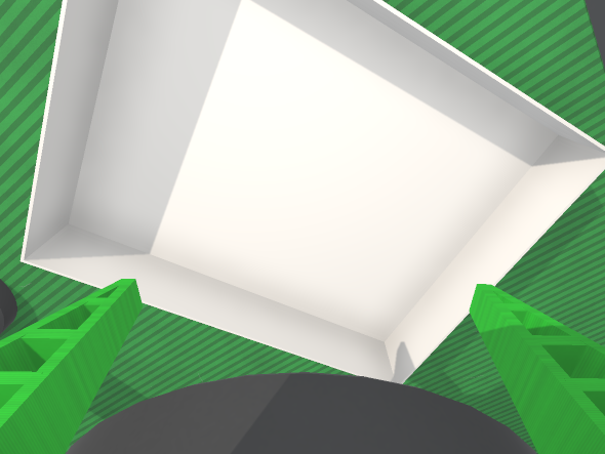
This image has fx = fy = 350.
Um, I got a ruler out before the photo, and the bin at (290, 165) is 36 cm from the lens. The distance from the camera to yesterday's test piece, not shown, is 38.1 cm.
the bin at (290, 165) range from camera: 36 cm.
